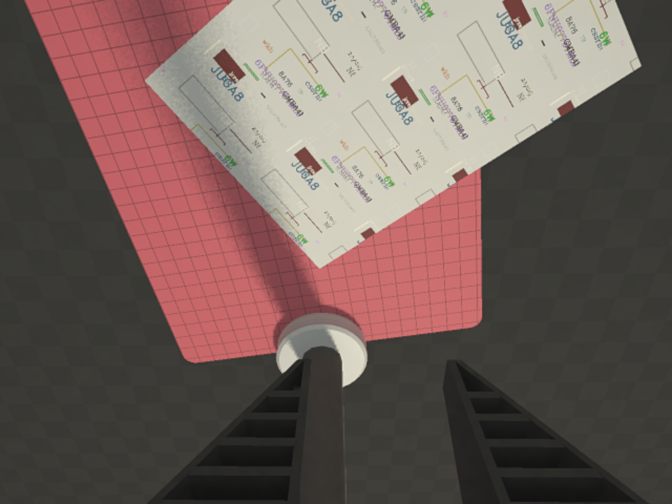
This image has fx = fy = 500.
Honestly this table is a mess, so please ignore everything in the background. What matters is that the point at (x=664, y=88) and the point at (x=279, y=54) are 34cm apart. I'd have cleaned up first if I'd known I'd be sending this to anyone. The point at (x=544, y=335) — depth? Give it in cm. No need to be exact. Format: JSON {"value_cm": 60}
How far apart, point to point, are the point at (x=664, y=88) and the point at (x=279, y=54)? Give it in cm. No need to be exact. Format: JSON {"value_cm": 34}
